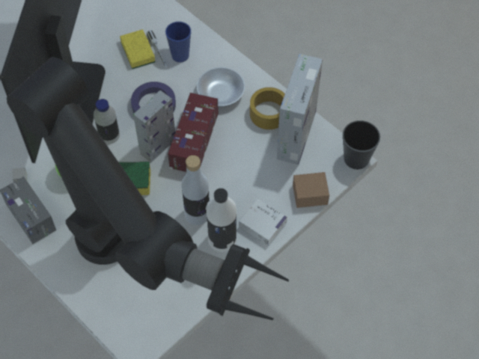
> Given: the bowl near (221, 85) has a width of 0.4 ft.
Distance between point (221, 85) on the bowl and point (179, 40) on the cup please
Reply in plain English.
A straight line from point (221, 85) on the bowl to point (179, 40) on the cup would be 0.6 ft long.
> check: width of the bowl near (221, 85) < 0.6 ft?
Yes.
